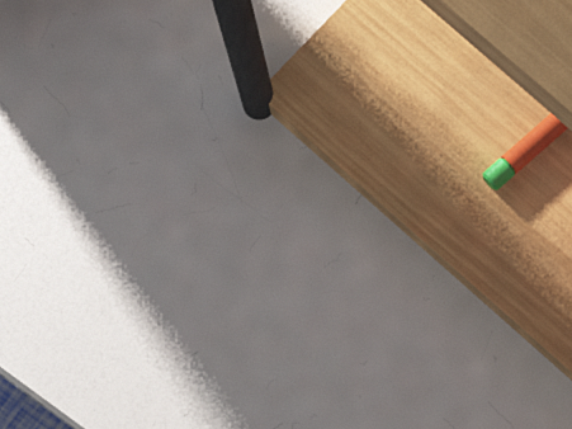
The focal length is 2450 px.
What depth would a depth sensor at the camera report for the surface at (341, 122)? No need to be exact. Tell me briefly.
The z-distance from the camera to the surface at (341, 122) is 95 centimetres.

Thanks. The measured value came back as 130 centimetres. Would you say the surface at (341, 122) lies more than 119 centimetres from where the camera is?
Yes

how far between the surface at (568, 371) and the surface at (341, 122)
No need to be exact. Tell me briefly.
Taking depth into account, the surface at (568, 371) and the surface at (341, 122) are 18 centimetres apart.

